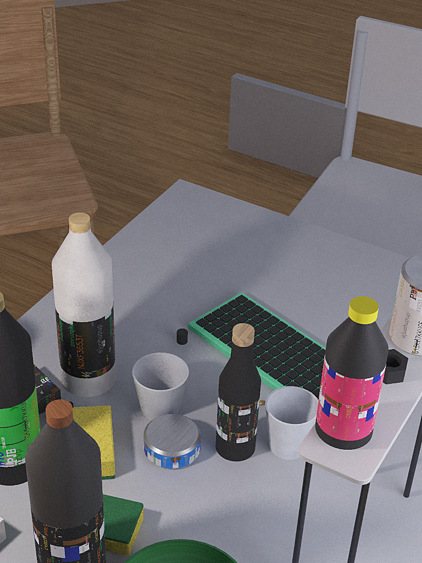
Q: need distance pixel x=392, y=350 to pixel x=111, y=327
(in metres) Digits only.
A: 0.48
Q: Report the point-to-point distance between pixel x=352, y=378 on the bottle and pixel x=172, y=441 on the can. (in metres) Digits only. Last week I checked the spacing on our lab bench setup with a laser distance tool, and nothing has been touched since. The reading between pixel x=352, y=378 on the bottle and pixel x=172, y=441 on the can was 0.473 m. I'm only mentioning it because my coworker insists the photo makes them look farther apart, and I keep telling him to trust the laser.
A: 0.473
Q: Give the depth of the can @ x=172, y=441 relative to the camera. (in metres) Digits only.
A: 1.47
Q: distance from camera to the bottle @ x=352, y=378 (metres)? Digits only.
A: 1.065
